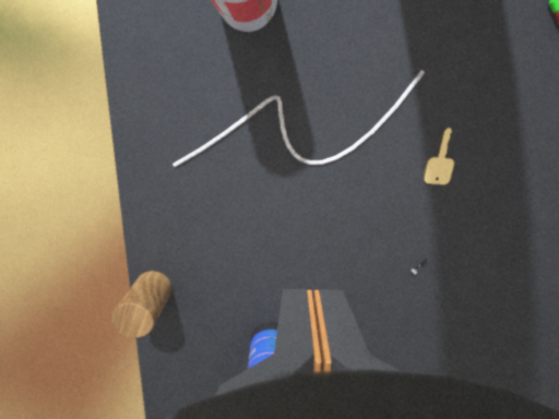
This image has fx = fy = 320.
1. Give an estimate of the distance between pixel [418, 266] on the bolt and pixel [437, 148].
Close to 5.3 inches.
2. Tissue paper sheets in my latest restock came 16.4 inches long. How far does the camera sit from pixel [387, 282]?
Pixel [387, 282] sits about 15 inches away.
